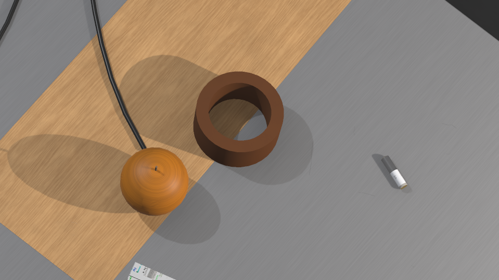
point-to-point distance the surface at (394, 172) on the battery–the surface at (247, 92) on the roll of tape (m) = 0.2
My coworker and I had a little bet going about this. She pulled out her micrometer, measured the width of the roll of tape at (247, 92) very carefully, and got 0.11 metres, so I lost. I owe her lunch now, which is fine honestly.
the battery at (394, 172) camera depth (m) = 2.19
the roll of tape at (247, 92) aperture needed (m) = 0.11
